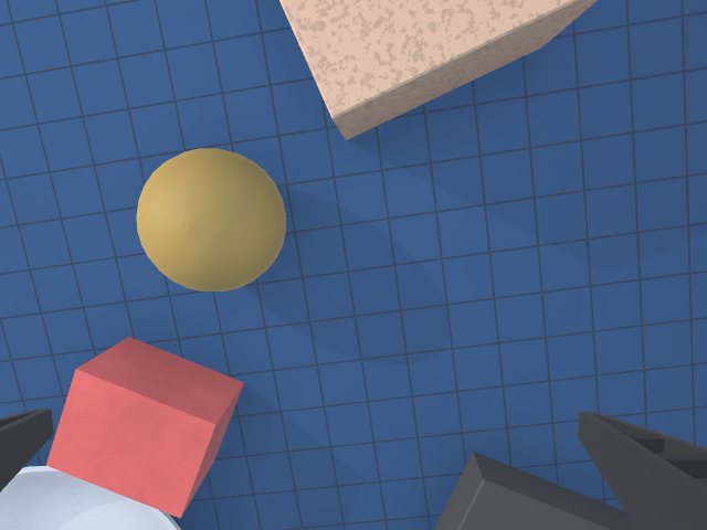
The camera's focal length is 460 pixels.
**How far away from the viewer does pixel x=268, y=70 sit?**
234 mm.

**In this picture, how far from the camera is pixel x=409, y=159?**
238 mm.

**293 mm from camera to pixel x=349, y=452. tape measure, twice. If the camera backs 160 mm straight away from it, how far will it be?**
453 mm.

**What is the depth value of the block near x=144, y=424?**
239 mm.

